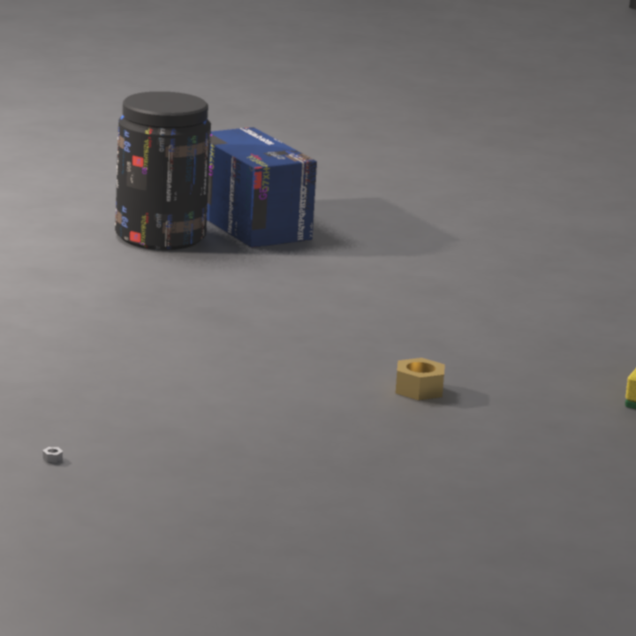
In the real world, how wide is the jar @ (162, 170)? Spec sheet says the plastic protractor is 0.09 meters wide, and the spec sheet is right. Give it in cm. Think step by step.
Distance: about 219.2 cm
Edge pixels: (116, 169), (208, 172)
Span in pixels = sqrt((208 - 116)^2 + (172 - 169)^2) = 92 px
Focal length: about 2320 px
Real span = distance * span in pixels / focal length = 219.2 * 92 / 2320 = 8.7 cm
